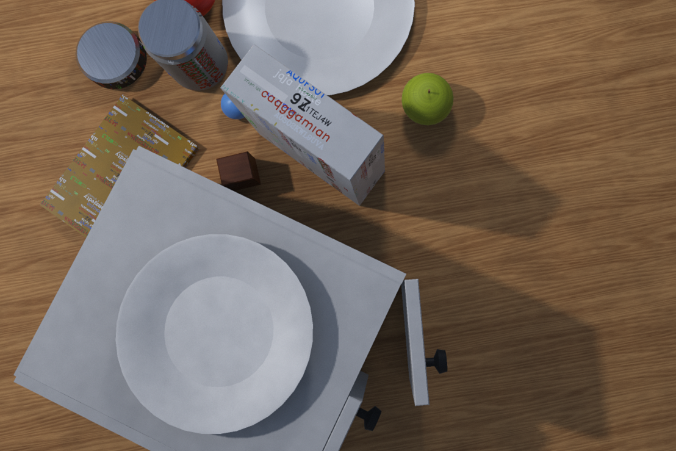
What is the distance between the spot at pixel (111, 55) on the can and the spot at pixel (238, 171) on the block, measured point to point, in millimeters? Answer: about 236 millimetres
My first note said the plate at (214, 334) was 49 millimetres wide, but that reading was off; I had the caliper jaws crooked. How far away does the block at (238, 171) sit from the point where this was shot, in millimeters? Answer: about 863 millimetres
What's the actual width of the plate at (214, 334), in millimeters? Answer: about 189 millimetres
